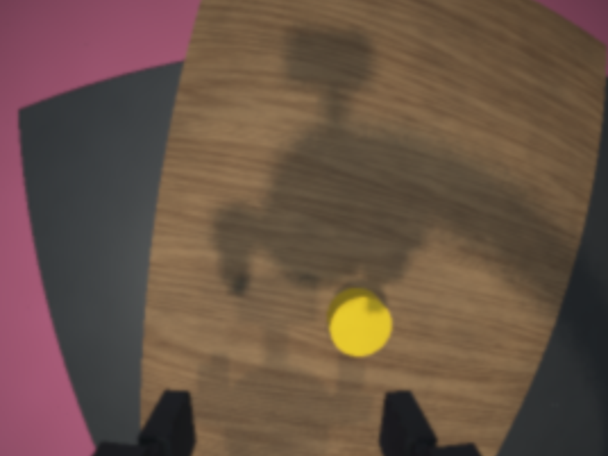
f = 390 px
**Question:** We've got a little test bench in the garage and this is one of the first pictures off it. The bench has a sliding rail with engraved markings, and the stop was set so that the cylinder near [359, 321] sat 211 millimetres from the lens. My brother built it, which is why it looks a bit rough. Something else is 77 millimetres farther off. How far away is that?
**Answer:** 288 millimetres.

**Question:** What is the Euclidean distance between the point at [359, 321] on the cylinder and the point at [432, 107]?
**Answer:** 135 millimetres.

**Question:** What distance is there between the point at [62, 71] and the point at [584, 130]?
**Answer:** 1050 millimetres.

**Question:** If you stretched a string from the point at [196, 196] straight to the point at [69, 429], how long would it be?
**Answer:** 1140 millimetres.

